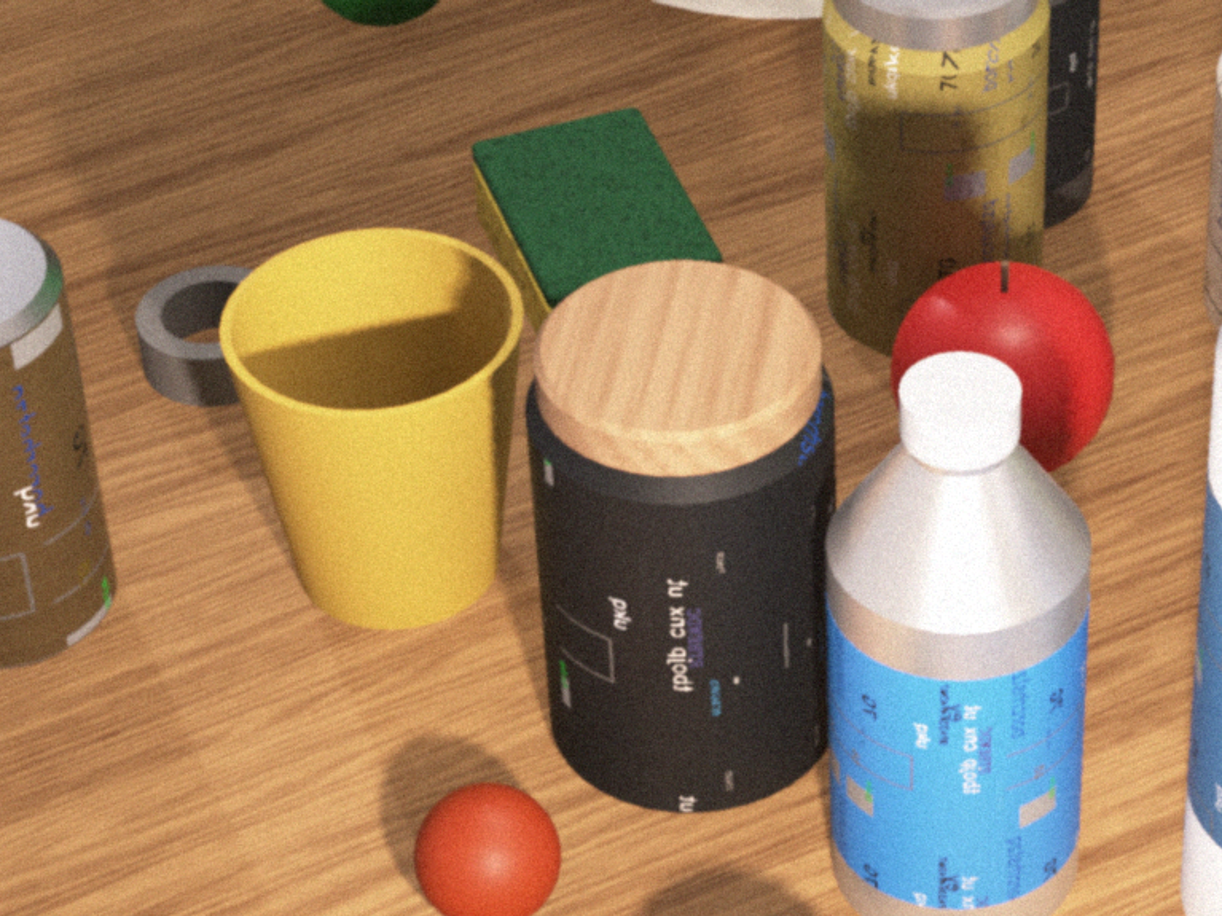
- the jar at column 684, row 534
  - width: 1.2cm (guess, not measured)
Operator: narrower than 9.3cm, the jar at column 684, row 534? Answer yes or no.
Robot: Yes.
